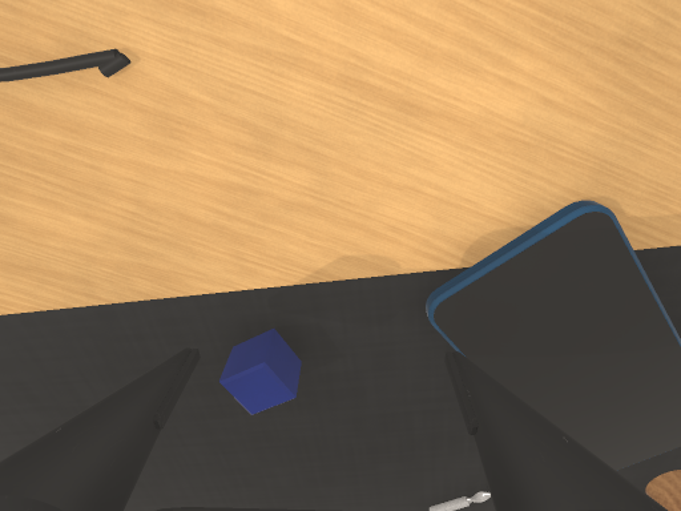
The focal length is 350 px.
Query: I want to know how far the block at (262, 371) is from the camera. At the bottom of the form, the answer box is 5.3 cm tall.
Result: The distance between the lens and the block at (262, 371) is 14.1 cm.
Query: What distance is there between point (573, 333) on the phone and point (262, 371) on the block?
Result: A straight line from point (573, 333) on the phone to point (262, 371) on the block would be 13.1 cm long.
